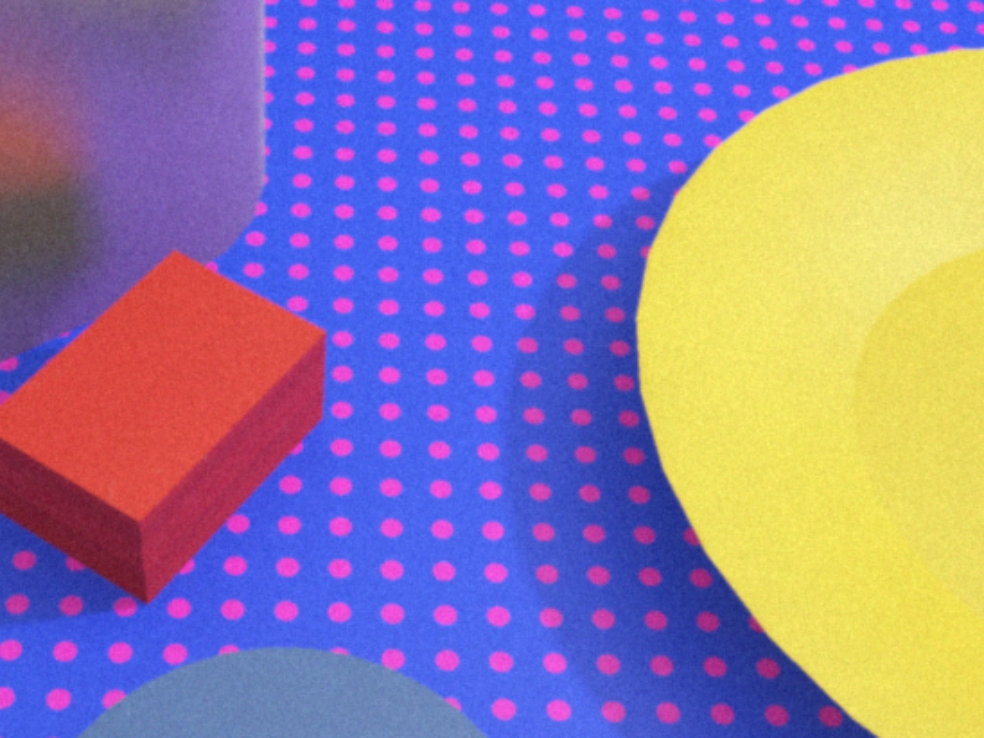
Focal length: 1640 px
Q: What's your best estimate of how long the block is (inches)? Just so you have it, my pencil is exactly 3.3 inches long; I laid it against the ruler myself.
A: Roughly 2.2 inches.
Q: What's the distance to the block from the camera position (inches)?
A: Roughly 10.5 inches.
